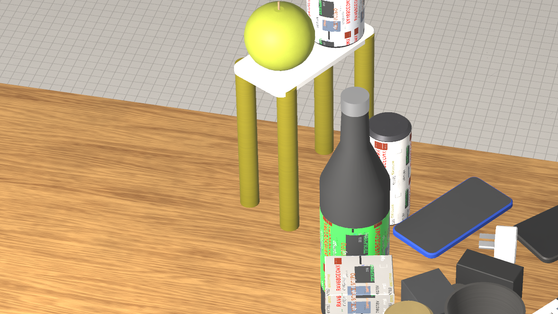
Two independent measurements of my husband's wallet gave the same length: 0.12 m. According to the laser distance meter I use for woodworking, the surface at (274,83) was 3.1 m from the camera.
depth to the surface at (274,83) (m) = 3.1
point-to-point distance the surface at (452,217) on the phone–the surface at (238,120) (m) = 0.33
